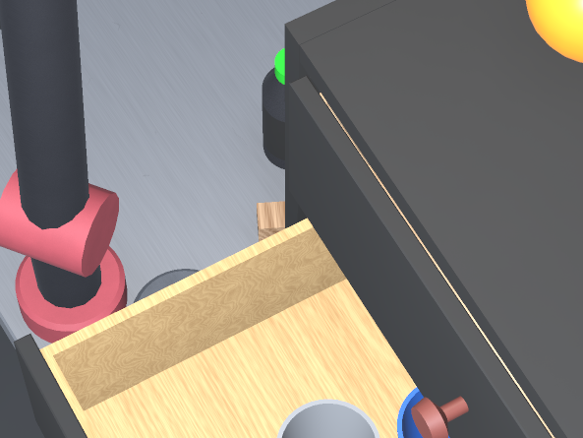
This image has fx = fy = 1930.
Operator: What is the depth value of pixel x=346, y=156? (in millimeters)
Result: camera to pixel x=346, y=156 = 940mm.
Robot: 940
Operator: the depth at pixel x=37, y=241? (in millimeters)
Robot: 1198
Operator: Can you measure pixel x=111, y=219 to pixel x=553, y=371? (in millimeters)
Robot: 434
